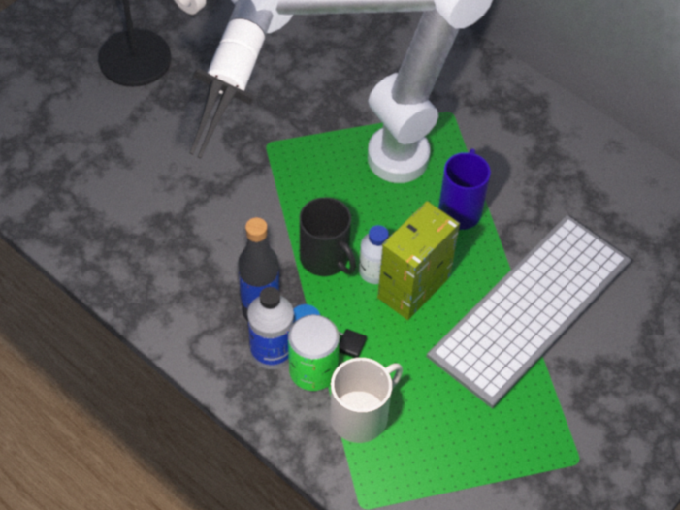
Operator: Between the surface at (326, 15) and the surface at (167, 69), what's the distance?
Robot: 0.32 meters.
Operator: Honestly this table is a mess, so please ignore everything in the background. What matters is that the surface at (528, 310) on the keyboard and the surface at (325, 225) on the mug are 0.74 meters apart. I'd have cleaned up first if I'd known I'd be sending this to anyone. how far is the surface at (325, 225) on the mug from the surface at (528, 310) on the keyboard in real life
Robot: 0.74 meters.
